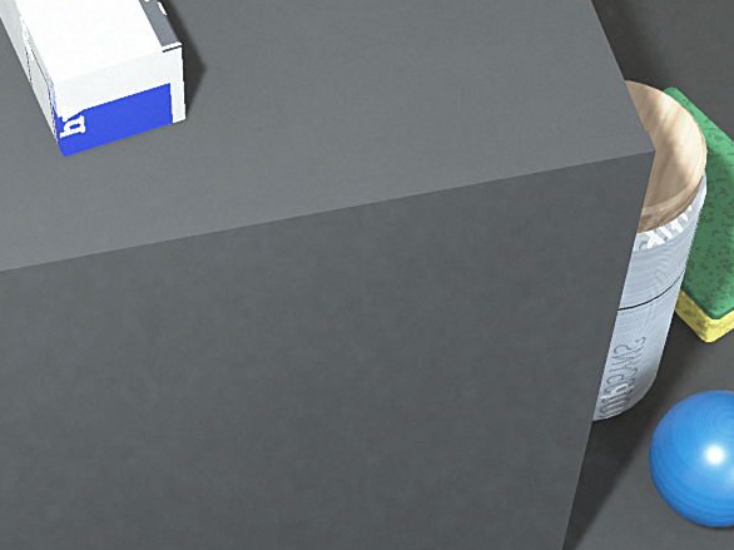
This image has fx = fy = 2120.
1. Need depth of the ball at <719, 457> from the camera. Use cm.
I'd estimate 86 centimeters.
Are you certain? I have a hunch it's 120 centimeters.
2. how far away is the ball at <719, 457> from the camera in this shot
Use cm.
Roughly 86 centimeters.
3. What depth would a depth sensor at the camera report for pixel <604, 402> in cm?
I'd estimate 91 centimeters.
